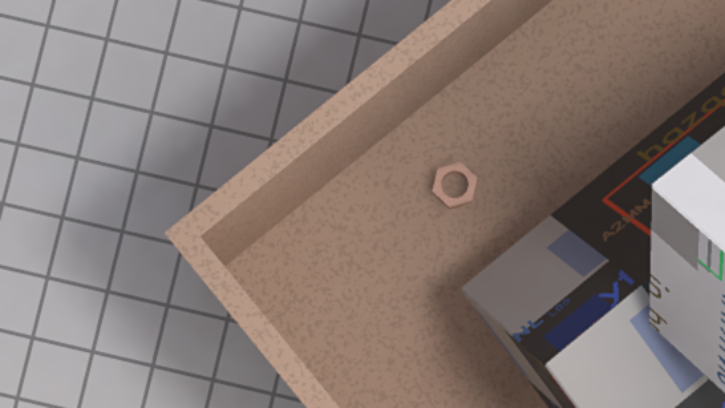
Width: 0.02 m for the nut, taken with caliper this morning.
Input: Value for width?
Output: 0.02 m
